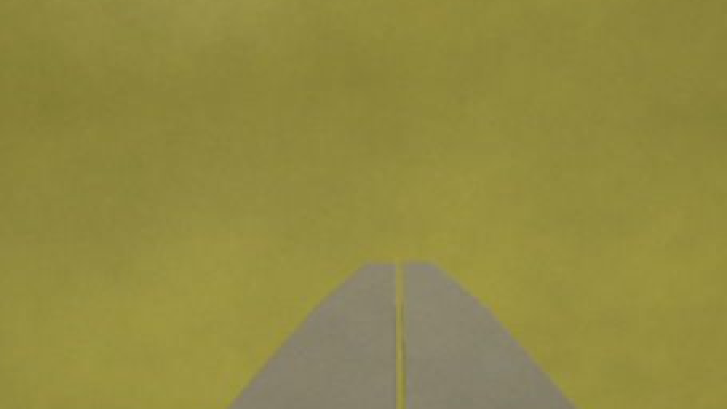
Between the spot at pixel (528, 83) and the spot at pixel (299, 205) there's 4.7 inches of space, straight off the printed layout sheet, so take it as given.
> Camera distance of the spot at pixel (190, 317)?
14.3 inches from the camera.
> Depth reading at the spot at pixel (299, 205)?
13.5 inches.
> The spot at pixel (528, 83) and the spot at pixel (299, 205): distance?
4.7 inches
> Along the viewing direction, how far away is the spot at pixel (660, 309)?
The camera is 14.1 inches from the spot at pixel (660, 309).
